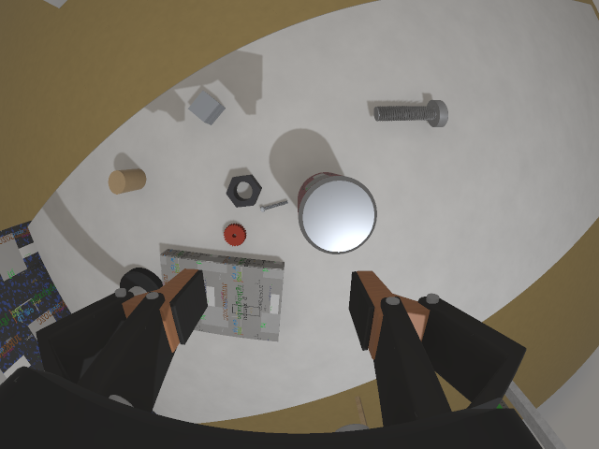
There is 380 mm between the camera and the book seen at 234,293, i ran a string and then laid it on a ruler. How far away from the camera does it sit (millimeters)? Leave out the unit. 380
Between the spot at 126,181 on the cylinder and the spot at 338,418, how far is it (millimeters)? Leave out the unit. 2404
